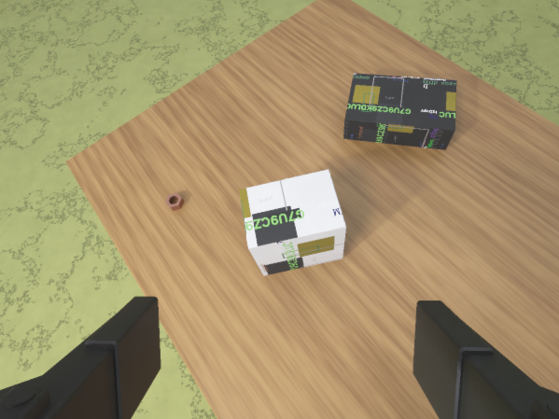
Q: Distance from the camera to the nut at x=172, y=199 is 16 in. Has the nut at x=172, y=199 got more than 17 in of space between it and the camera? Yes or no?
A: No.
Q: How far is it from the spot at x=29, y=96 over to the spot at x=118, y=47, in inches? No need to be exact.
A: 18 in.
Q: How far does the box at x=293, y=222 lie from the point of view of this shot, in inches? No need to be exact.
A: 12 in.
